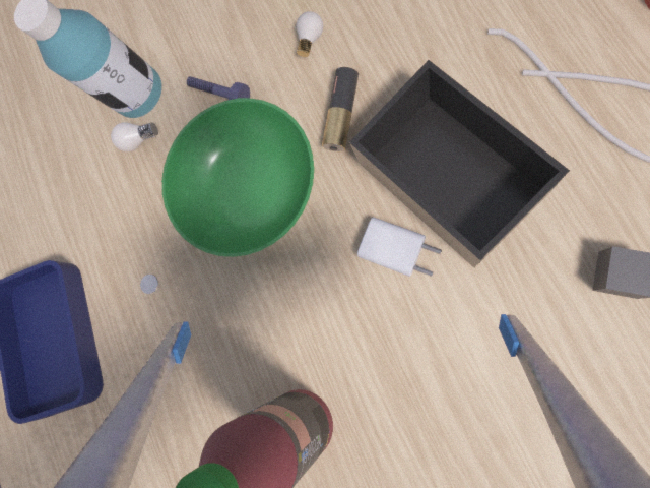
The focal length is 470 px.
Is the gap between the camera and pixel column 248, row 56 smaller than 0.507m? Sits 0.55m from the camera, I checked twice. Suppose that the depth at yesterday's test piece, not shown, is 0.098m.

nope

